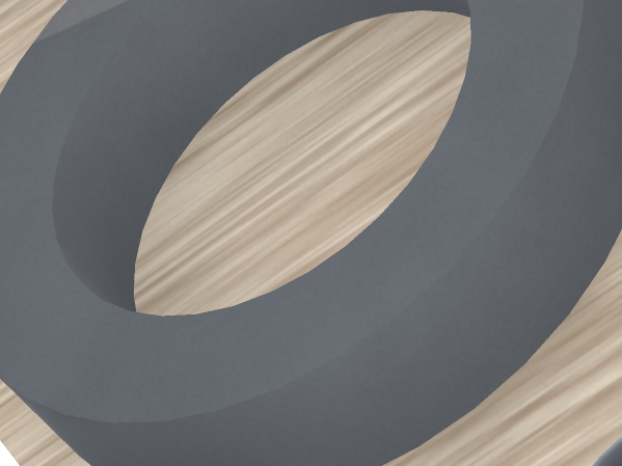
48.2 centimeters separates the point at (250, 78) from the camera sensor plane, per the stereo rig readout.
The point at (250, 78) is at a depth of 48.2 centimeters.
